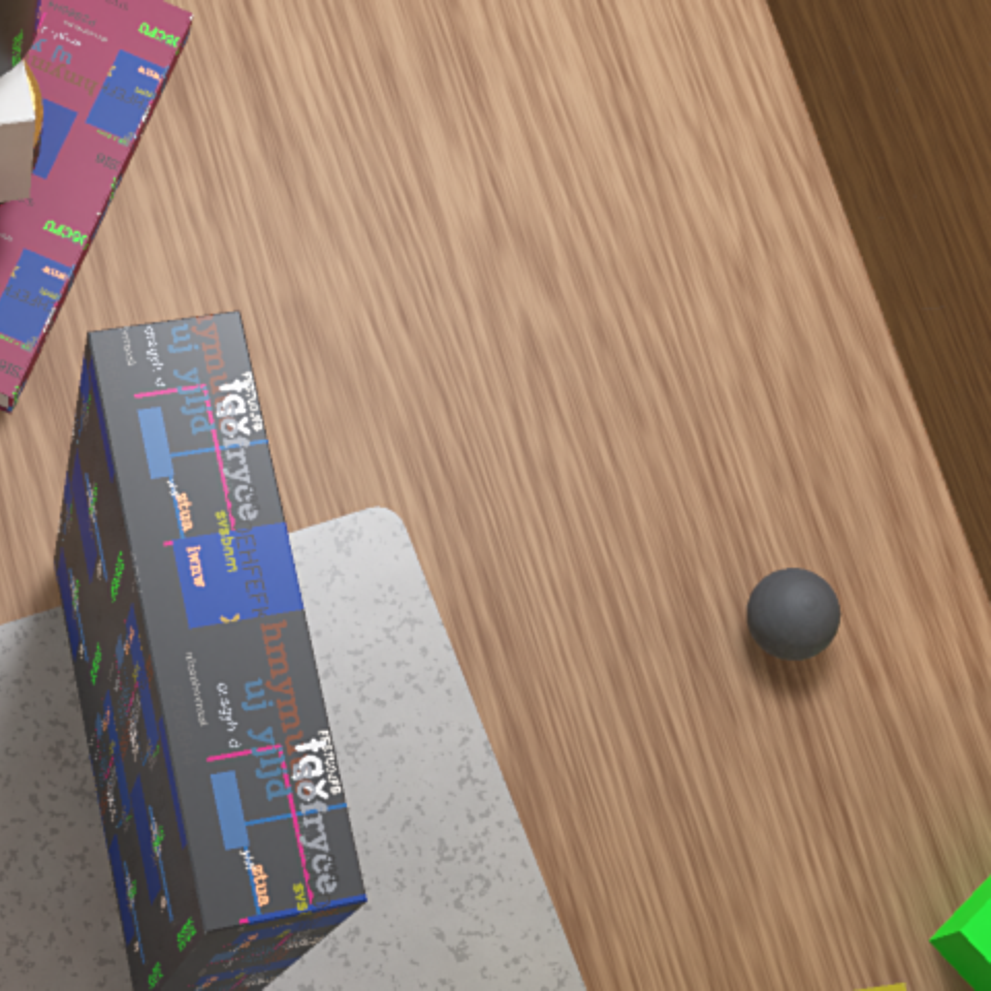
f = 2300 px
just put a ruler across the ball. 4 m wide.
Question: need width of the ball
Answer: Roughly 4 centimetres. The 4 m figure must have the wrong number or unit.

